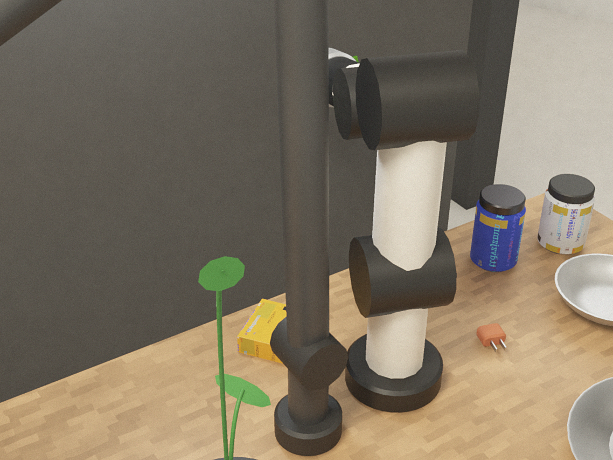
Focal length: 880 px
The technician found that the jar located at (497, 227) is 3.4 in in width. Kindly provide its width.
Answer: 3.4 in
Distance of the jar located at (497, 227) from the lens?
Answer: approx. 61.8 in
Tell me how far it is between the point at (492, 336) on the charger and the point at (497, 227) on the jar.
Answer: approx. 8.6 in
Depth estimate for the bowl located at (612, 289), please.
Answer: approx. 62.4 in
